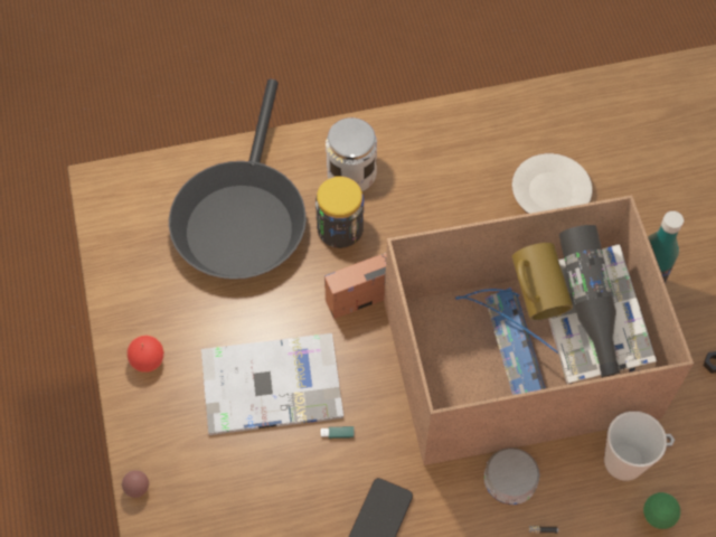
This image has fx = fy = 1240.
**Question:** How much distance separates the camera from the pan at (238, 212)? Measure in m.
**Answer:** 2.21 m.

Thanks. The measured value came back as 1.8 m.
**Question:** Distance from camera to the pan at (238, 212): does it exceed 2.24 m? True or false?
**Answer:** False.

